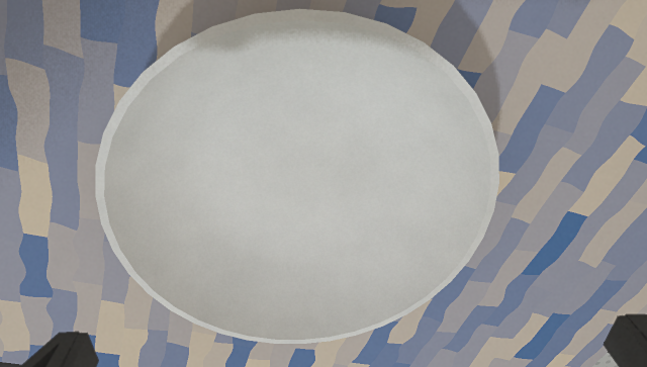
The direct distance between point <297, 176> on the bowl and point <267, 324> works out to 7.2 centimetres.
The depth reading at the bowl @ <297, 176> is 19.7 centimetres.
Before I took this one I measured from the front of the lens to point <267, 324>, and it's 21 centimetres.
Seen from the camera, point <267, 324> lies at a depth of 21 centimetres.
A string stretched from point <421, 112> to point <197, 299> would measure 12.3 centimetres.
